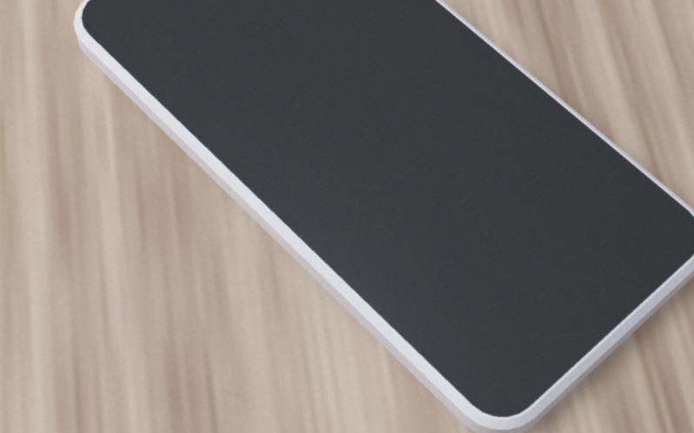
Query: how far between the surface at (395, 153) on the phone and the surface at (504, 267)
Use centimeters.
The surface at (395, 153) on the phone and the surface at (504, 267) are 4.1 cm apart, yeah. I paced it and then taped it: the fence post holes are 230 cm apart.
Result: The surface at (395, 153) on the phone and the surface at (504, 267) are 4.1 cm apart.
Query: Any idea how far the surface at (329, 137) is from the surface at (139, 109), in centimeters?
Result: The direct distance between the surface at (329, 137) and the surface at (139, 109) works out to 5.3 cm.
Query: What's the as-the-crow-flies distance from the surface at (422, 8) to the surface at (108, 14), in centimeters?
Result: The segment joining the surface at (422, 8) and the surface at (108, 14) has a length of 8.3 cm.
